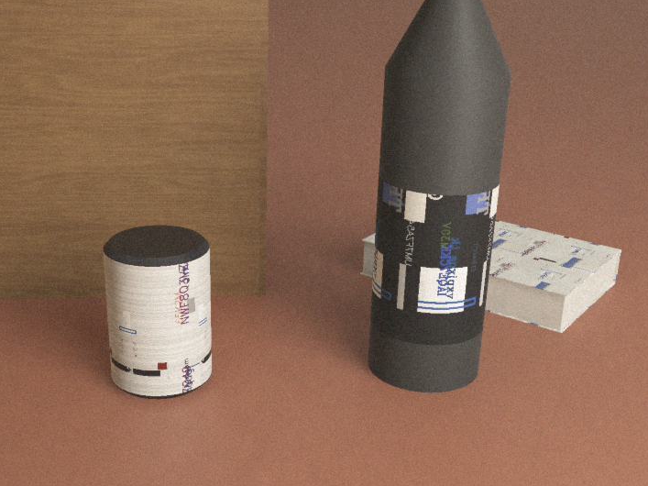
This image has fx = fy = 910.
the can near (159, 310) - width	7.1 centimeters
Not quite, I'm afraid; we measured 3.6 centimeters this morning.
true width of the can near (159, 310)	3.6 centimeters
